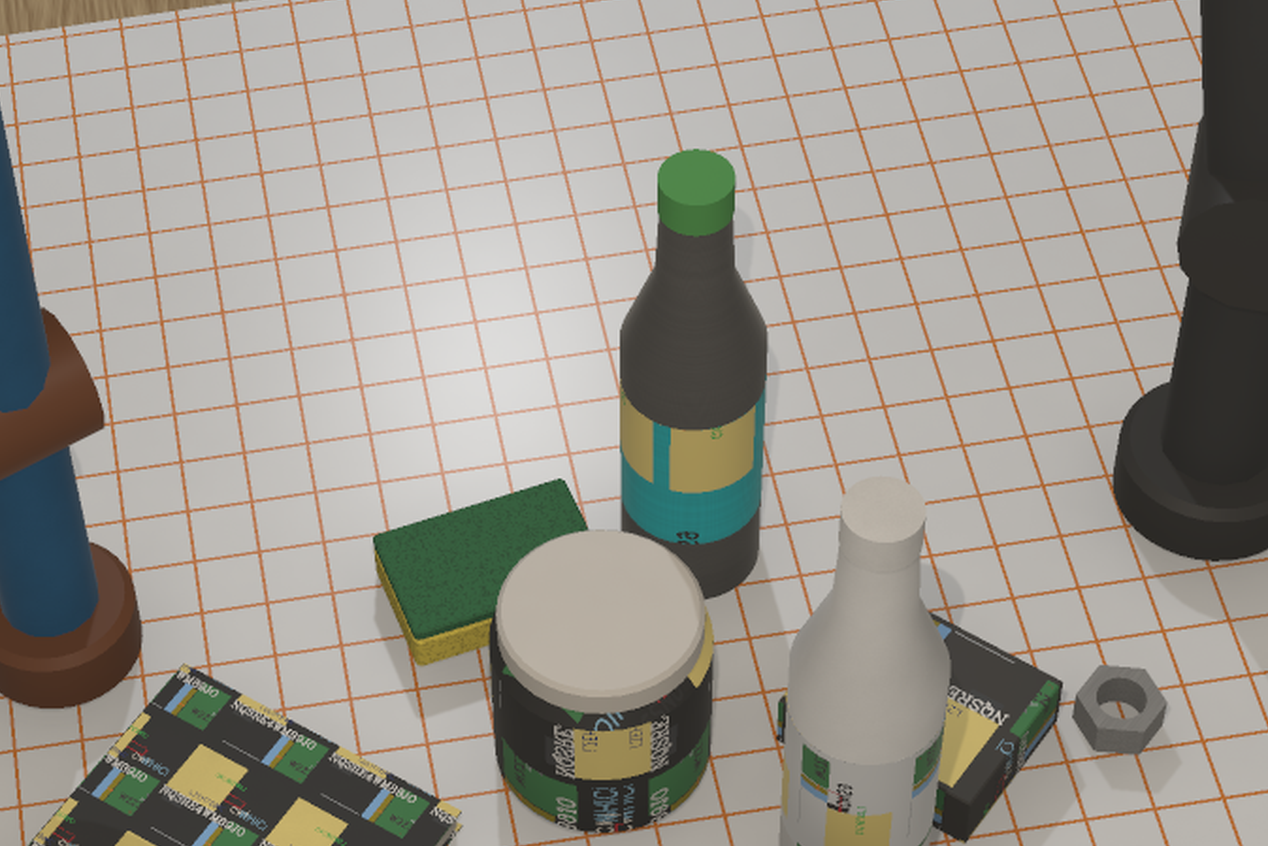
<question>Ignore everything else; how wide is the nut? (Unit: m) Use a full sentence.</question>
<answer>In reality, the nut is 0.04 m wide.</answer>
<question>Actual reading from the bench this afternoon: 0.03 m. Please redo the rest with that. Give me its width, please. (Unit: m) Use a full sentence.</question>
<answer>The width of the nut is 0.03 m.</answer>
